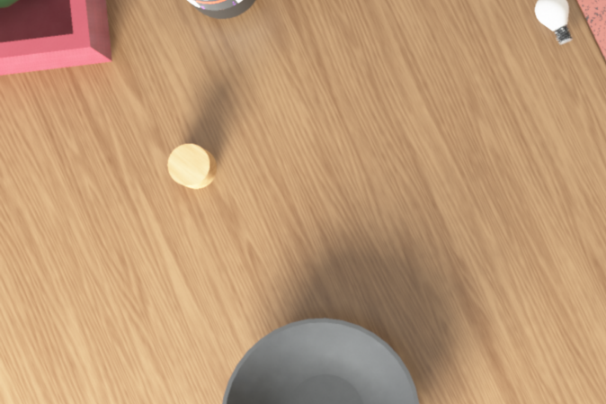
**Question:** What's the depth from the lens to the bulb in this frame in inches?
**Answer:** roughly 47.9 in

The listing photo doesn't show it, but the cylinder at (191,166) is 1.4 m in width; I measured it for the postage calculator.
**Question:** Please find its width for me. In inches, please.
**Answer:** It looks closer to 1.4 in, so I'd double-check that 1.4 m.

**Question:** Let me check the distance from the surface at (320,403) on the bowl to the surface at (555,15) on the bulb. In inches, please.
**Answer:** roughly 13.4 in

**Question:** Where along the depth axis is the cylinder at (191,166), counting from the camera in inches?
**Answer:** roughly 46.9 in

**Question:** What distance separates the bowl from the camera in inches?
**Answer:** roughly 47.6 in

